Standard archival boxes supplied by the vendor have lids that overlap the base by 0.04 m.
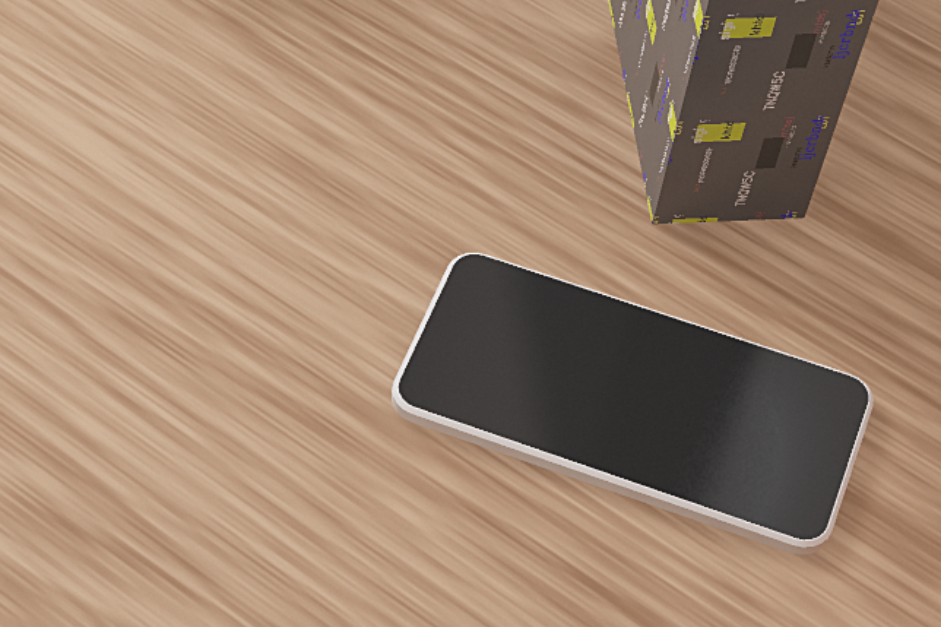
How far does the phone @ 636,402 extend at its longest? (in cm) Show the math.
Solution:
Distance from the camera ≈ 77.8 cm
Opposite edges: (418, 329), (850, 473)
Size in pixels = √((850 − 418)² + (473 − 329)²) = 455 px
Focal length ≈ 2250 px
True size = distance from the camera × size in pixels ÷ focal length = 77.8 × 455 ÷ 2250 = 15.7 cm
